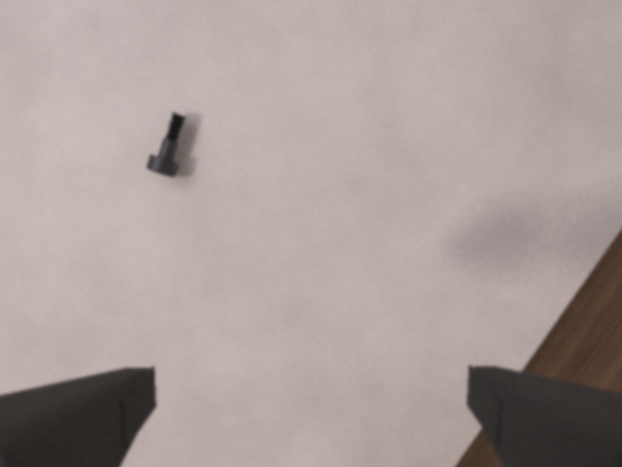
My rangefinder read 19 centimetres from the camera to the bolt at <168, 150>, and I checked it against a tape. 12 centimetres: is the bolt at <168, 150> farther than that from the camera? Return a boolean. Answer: true
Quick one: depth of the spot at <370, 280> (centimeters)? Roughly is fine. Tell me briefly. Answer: It's 21 centimetres away.
